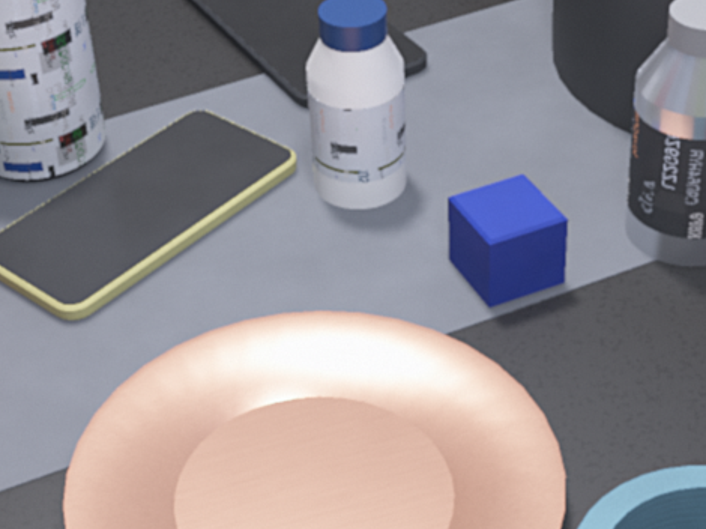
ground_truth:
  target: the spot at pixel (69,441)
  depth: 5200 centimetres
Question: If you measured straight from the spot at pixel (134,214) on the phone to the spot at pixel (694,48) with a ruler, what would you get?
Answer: 25.9 centimetres.

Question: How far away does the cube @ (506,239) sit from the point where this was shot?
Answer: 64.7 centimetres.

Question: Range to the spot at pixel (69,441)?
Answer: 5200 centimetres can't be right. It looks like about 61.5 centimetres.

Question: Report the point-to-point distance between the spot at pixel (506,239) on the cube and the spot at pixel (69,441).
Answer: 19.4 centimetres.

